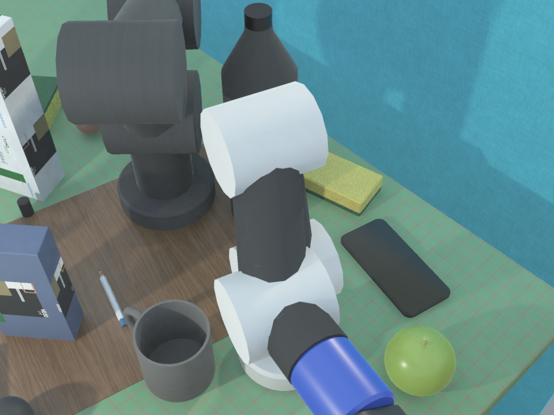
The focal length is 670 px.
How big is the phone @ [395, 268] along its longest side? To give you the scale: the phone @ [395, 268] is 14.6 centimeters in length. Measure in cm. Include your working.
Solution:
Actual size ≈ 14.6 cm (from the question)
No estimate is needed, so the answer is 14.6 cm.
